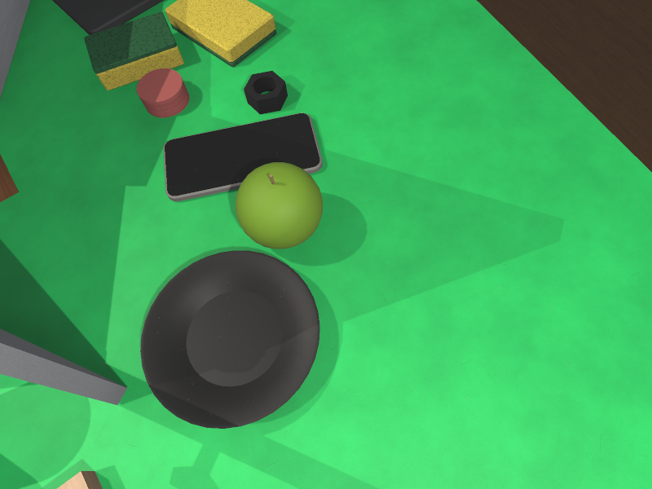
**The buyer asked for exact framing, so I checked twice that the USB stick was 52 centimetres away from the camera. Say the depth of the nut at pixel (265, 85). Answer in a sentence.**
In camera coordinates, the nut at pixel (265, 85) has a depth of 48.5 centimetres.

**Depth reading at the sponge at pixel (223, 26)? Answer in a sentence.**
Relative to the camera, the sponge at pixel (223, 26) sits at a depth of 50.6 centimetres.

